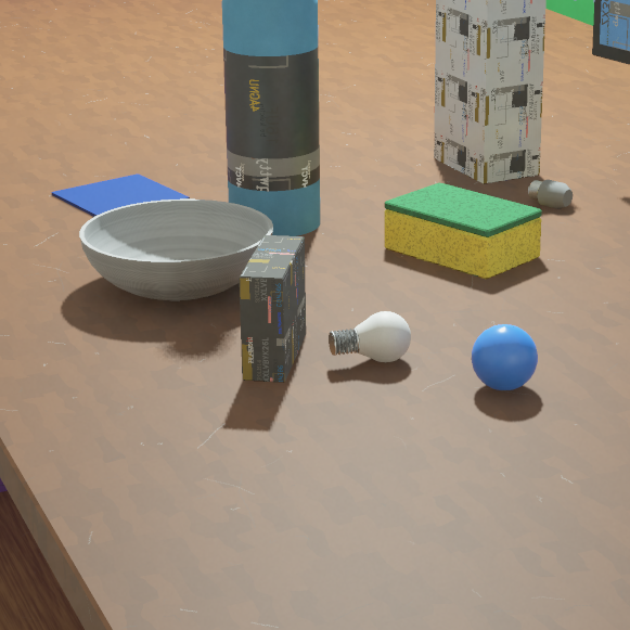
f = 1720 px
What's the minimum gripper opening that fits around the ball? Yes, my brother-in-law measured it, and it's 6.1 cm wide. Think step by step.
Physical size: about 6.1 cm, as given
Answer: 6.1 cm
